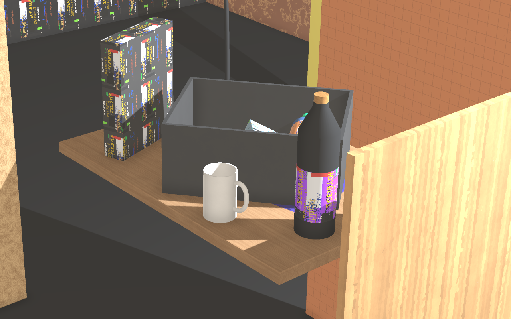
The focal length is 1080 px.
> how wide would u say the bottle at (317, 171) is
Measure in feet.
0.3 feet.
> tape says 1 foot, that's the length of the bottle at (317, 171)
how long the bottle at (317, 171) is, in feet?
1 foot.
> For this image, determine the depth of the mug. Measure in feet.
7.2 feet.
